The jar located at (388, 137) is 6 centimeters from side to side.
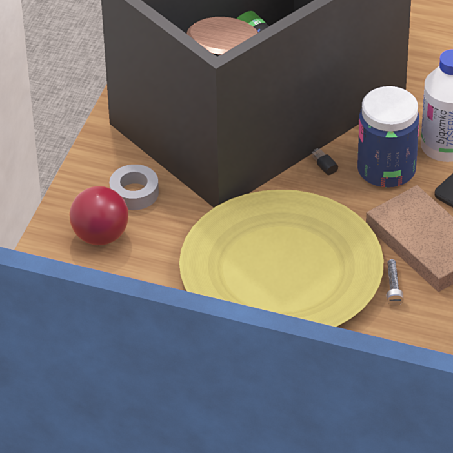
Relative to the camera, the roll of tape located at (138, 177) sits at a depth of 233 centimeters.
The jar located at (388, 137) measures 6 centimeters across.
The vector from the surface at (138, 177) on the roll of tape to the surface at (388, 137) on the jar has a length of 27 centimeters.
